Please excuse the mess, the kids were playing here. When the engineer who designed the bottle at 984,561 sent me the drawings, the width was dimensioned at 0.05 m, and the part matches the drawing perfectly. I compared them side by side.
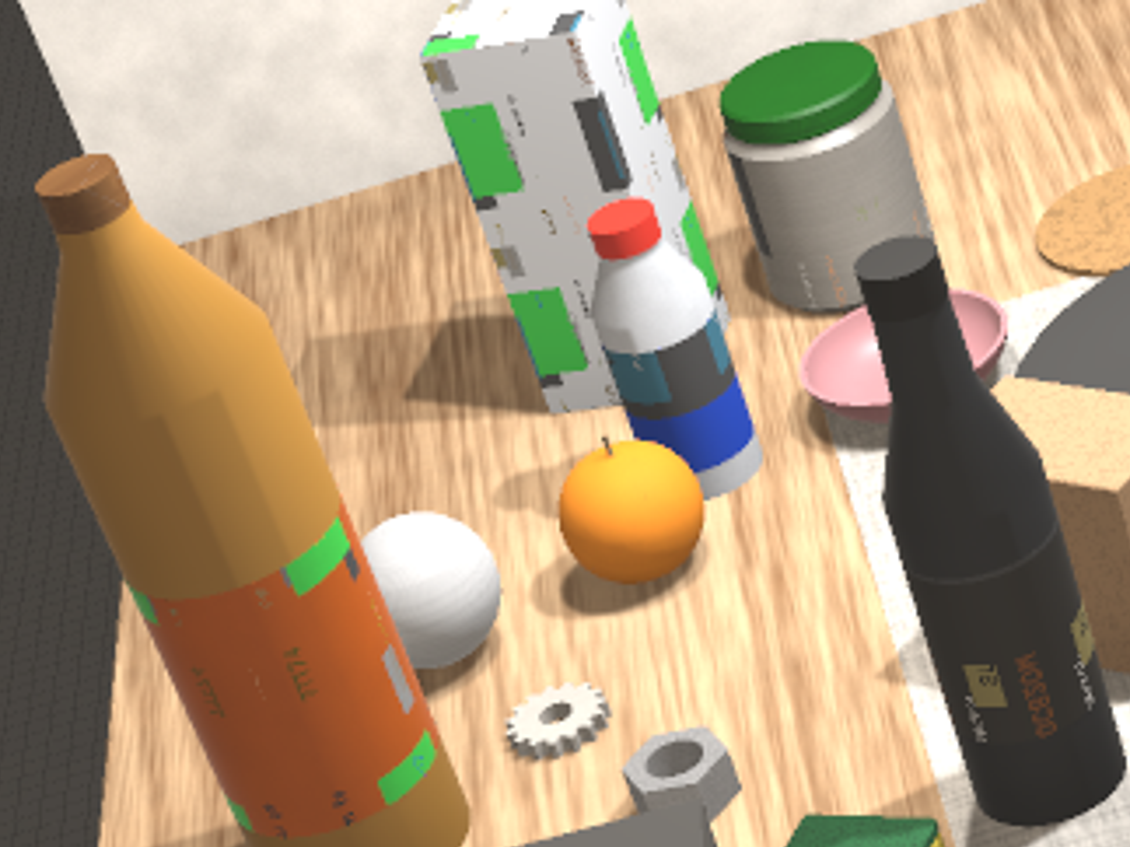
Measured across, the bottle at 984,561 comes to 0.05 m.
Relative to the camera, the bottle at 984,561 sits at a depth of 1.17 m.
